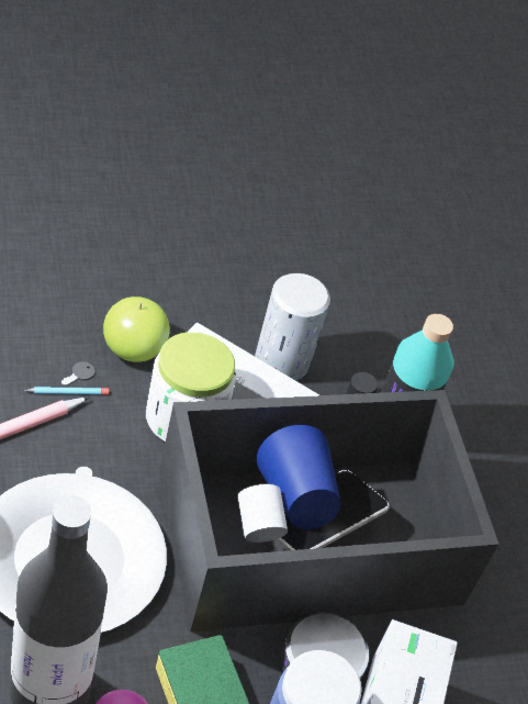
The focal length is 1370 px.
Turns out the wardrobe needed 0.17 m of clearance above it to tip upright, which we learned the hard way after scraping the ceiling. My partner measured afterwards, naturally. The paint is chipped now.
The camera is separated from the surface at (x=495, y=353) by 1.7 m.
